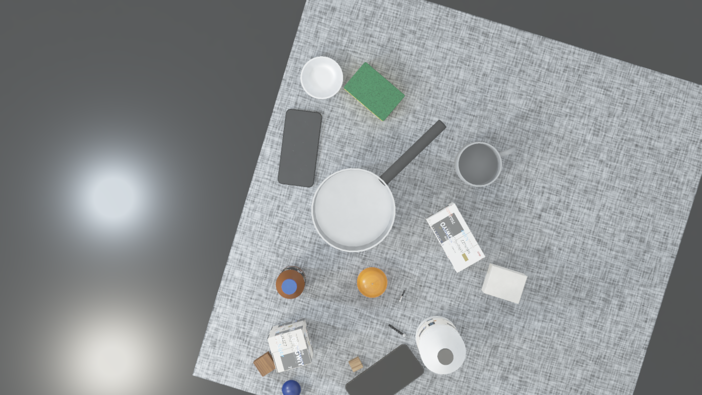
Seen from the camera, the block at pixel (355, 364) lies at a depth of 3.27 m.
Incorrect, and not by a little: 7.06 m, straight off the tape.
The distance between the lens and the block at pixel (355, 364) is 7.06 m.
